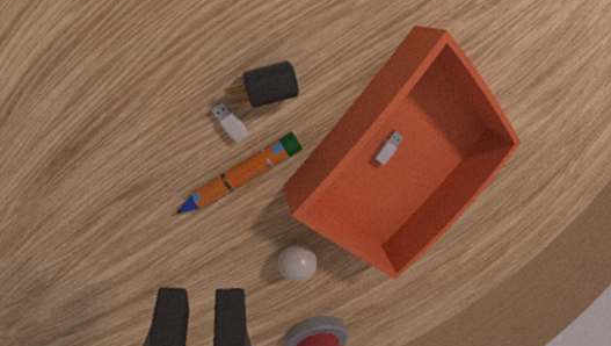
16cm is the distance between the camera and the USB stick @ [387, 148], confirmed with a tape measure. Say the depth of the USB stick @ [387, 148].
16cm

